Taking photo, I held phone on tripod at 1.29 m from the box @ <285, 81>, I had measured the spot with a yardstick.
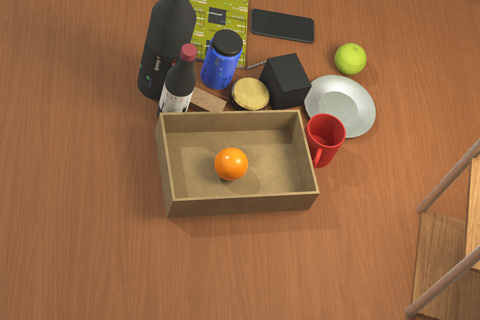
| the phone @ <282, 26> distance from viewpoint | 1.42 m |
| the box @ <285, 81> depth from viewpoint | 1.29 m |
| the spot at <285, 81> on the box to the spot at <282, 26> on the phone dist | 0.16 m |
